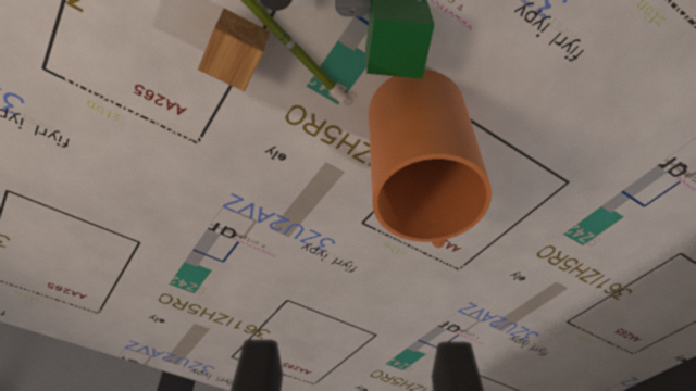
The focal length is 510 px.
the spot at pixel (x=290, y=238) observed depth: 464 mm
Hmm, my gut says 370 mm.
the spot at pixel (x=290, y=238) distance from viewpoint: 464 mm
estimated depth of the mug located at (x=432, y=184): 361 mm
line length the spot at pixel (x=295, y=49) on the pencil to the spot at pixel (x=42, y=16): 162 mm
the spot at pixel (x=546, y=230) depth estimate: 456 mm
